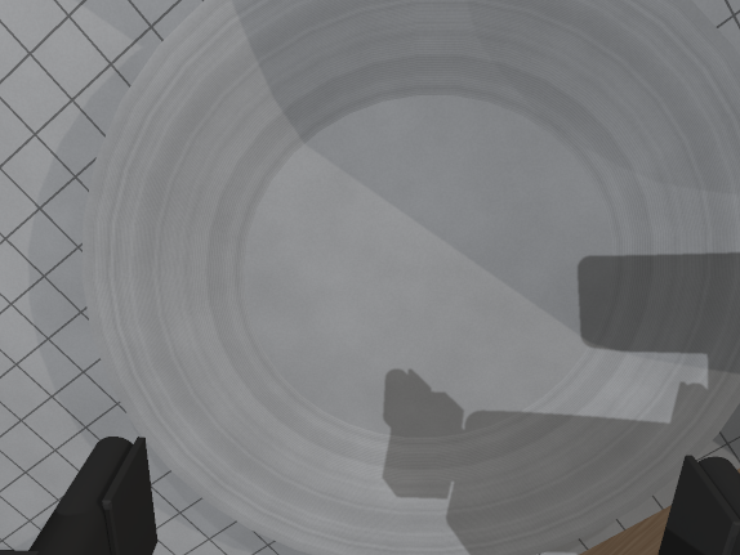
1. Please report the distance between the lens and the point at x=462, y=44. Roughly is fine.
About 20 centimeters
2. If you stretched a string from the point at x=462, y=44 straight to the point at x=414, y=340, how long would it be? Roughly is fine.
About 11 centimeters
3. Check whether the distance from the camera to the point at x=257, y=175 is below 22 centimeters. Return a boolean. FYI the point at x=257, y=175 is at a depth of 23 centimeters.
False
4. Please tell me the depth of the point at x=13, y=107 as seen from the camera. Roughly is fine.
About 23 centimeters
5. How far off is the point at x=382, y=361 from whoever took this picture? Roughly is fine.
About 26 centimeters
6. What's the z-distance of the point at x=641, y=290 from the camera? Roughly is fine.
About 25 centimeters
